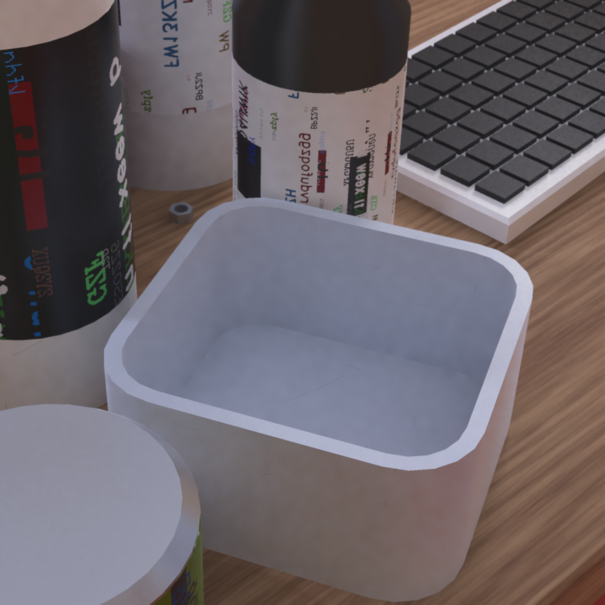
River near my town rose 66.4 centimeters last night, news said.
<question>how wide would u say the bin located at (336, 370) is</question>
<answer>14.1 centimeters</answer>
